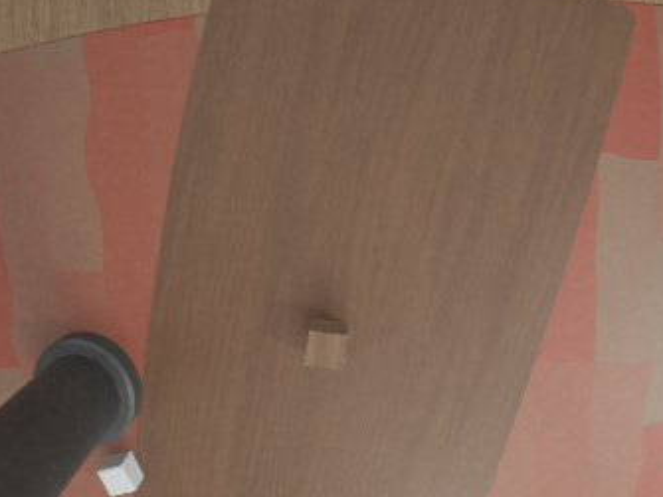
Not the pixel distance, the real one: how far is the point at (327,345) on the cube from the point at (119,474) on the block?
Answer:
It comes to 203 millimeters.
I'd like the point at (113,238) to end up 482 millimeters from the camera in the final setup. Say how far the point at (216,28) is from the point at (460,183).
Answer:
roughly 198 millimeters
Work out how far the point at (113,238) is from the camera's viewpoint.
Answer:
Estimated at 457 millimeters.
